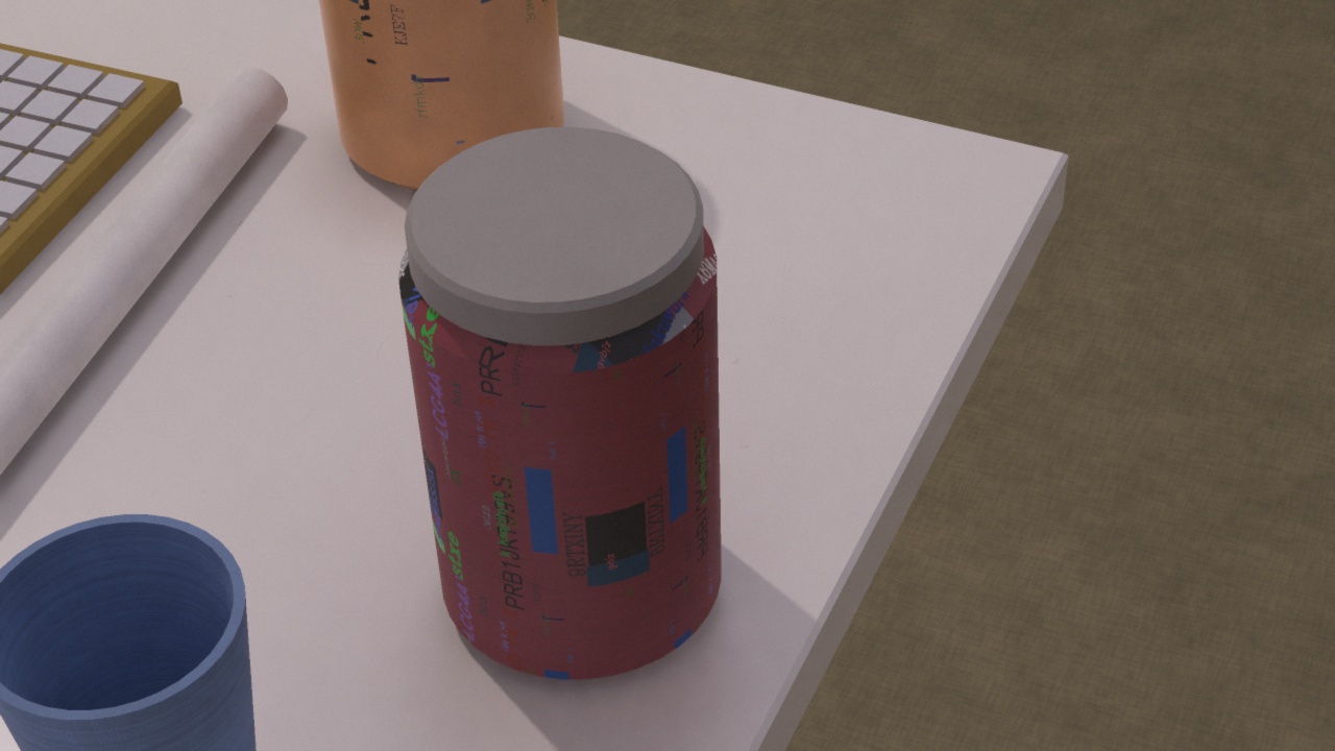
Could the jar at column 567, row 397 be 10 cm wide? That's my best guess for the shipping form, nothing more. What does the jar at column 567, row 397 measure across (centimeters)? Roughly 8.5 cm
